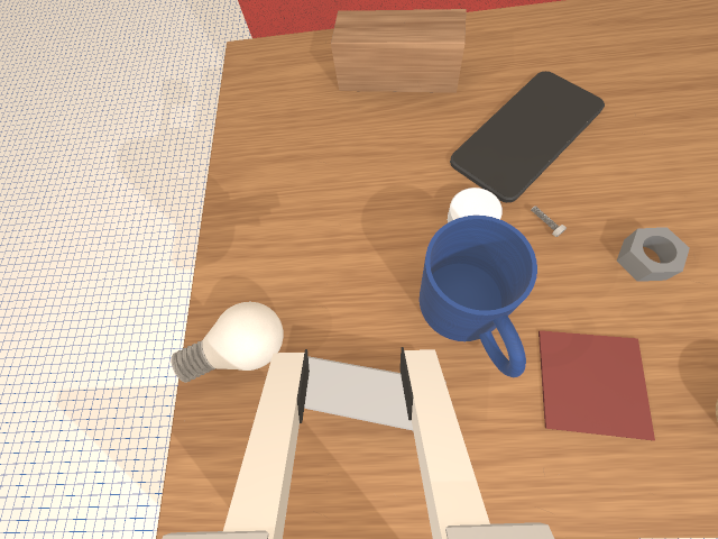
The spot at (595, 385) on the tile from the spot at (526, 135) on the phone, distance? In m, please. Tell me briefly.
Looks like 0.234 m.

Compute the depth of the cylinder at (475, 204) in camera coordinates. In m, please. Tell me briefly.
Looks like 0.327 m.

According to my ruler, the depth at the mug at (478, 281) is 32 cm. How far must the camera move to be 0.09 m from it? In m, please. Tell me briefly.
That comes to 0.23 m.

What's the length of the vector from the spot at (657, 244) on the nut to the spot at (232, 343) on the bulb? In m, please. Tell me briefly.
I get 0.351 m.

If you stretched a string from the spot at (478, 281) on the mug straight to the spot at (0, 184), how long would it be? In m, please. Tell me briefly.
I get 1.775 m.

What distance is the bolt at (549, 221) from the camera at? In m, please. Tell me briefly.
It's 0.33 m away.

